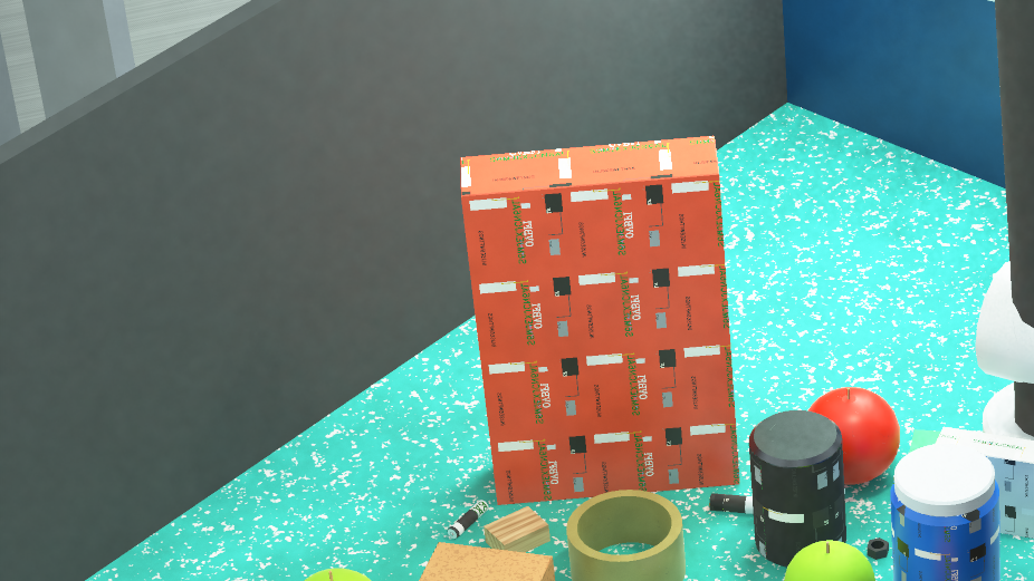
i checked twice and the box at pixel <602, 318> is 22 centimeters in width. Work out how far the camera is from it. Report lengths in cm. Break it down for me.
True size ≈ 22.0 cm (from the question)
Endpoints: (477, 331), (727, 309)
Size in the image = sqrt((727 - 477)^2 + (331 - 309)^2) = 251 px
Focal length ≈ 3680 px
Depth = focal length * true size / size in the image = 3680 * 22.0 / 251 = 322.5 cm
